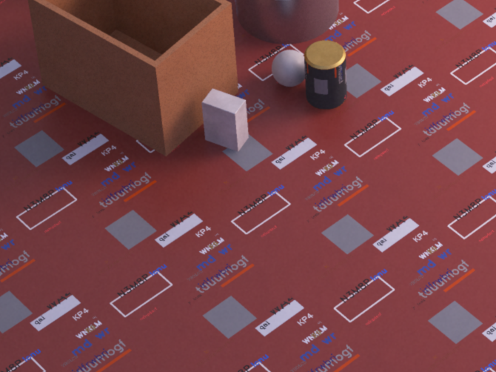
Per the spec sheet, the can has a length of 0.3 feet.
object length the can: 0.3 feet
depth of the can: 9 feet
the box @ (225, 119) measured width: 0.2 feet
